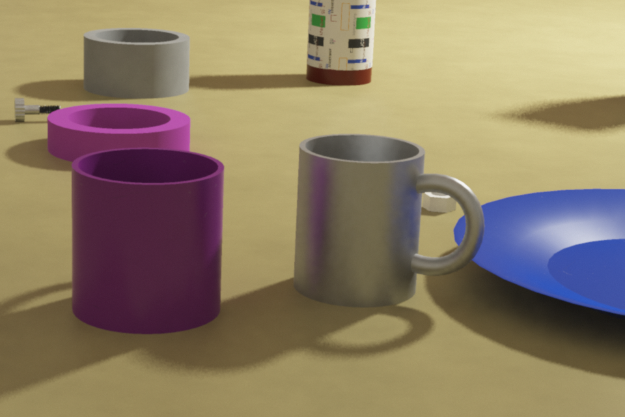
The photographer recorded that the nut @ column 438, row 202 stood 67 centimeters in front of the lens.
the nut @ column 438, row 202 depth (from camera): 67 centimeters
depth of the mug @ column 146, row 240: 49 centimeters
